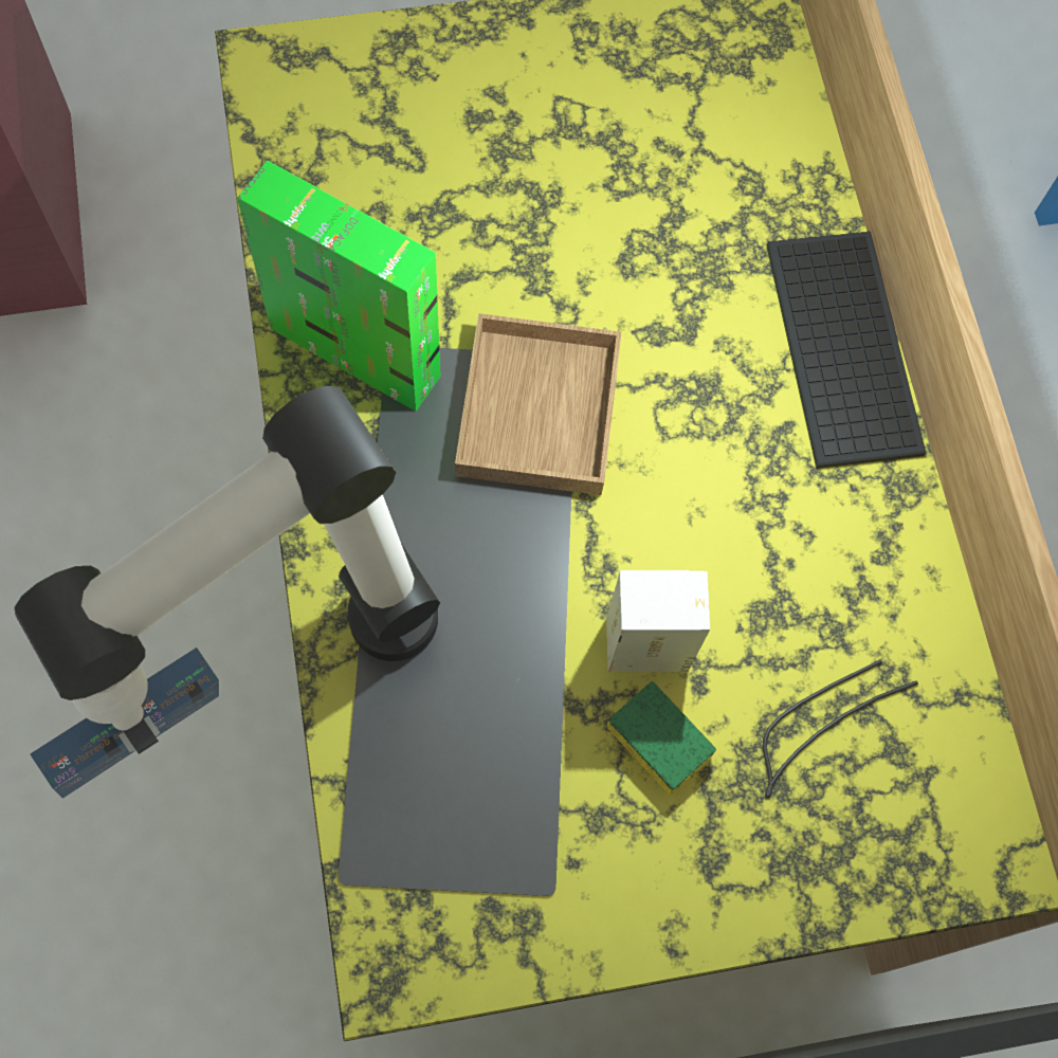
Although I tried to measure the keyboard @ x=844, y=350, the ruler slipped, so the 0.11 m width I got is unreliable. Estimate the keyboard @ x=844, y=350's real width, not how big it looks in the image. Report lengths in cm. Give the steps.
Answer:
Depth: about 179.2 cm
Edges: (793, 360), (896, 337)
Apparent size = sqrt((896 - 793)^2 + (360 - 337)^2) = 106 px
Focal length: about 1500 px
Physical size = depth * apparent size / focal length = 179.2 * 106 / 1500 = 12.7 cm
